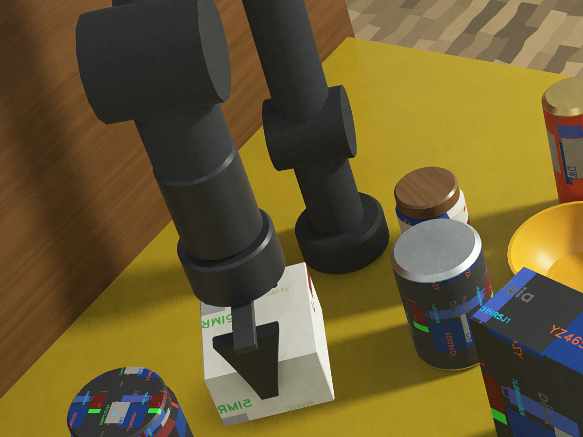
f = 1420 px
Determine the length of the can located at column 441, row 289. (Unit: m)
0.126
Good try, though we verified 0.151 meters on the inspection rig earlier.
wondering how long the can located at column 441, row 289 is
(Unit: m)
0.151
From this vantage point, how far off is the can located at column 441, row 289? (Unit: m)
1.333
